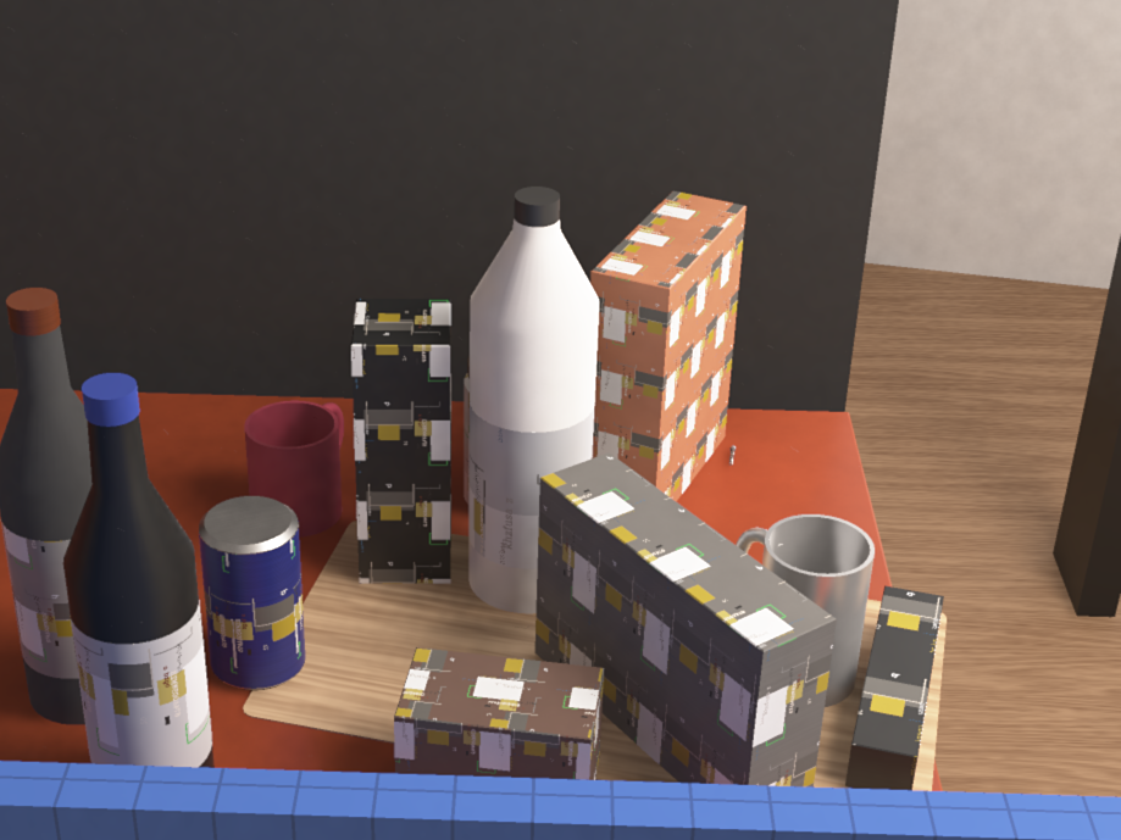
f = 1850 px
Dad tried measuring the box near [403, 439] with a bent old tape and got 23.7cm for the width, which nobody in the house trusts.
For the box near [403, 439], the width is 6.7cm.
